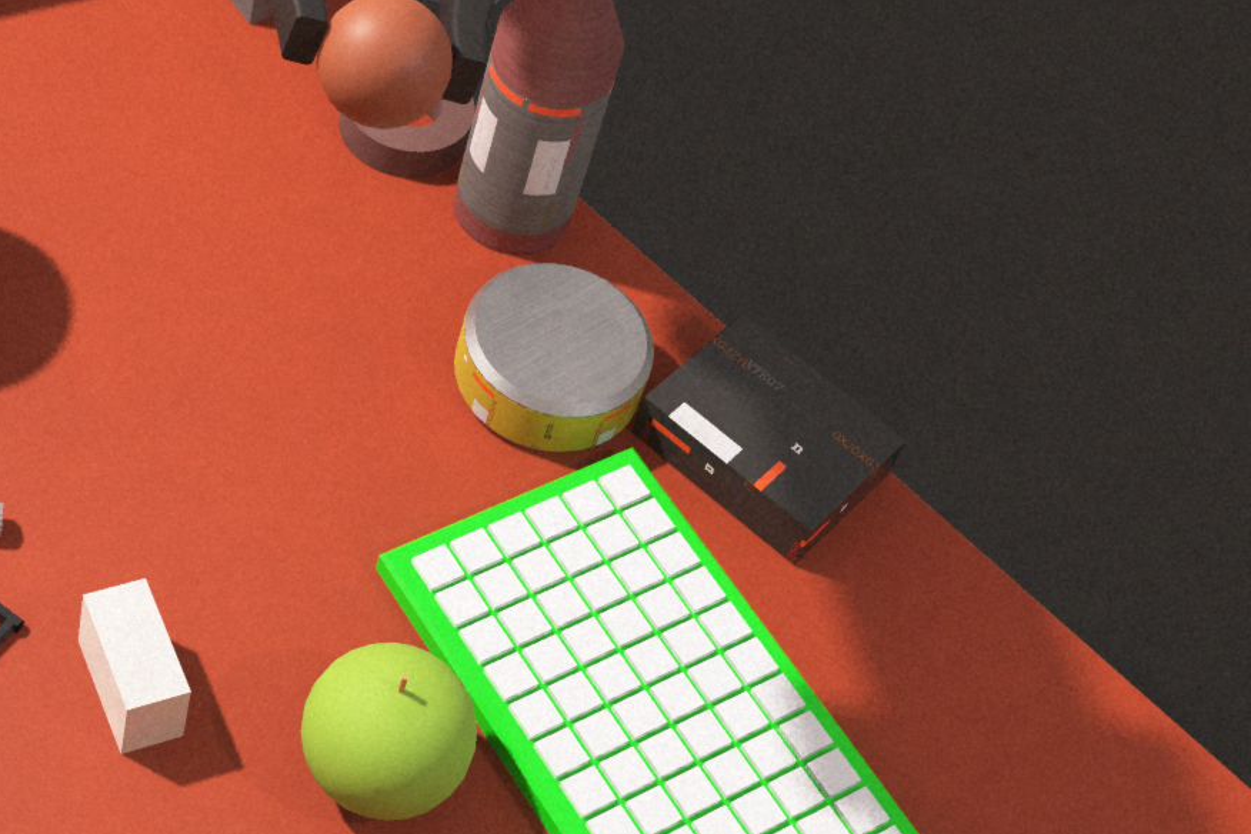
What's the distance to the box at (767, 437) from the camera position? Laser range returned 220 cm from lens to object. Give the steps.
Distance from the camera ~ 220.0 cm (given)
Answer: 220.0 cm
